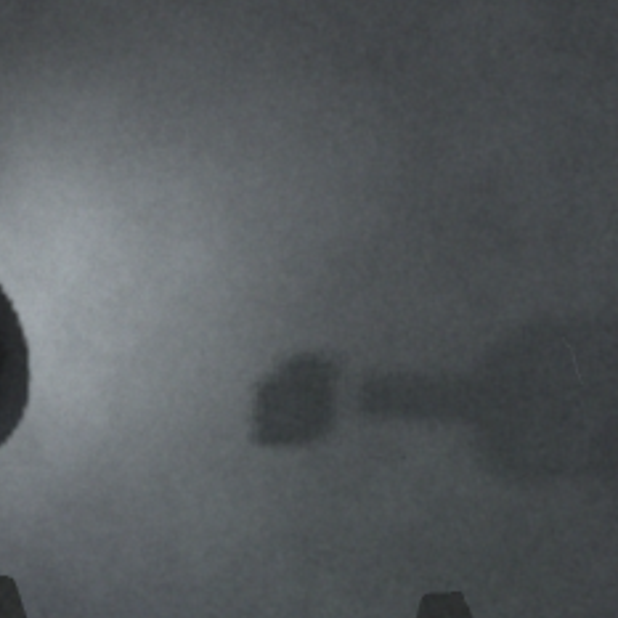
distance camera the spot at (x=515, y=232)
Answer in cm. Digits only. 18.7
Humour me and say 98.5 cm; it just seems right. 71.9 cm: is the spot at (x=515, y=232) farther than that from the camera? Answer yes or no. no
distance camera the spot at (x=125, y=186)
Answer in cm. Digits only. 17.8
